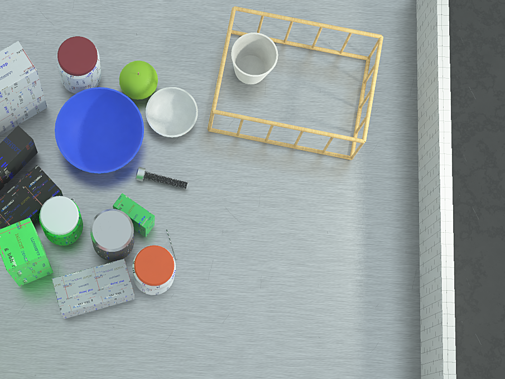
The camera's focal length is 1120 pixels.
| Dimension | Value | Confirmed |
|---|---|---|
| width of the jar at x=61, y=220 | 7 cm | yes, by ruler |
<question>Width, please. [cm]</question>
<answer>The width across the jar at x=61, y=220 works out to 7 cm.</answer>
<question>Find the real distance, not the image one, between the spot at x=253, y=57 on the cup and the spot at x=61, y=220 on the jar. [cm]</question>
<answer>A straight line from the spot at x=253, y=57 on the cup to the spot at x=61, y=220 on the jar would be 49 cm long.</answer>
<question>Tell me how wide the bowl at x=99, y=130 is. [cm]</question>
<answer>Width-wise, the bowl at x=99, y=130 comes in at 16 cm.</answer>
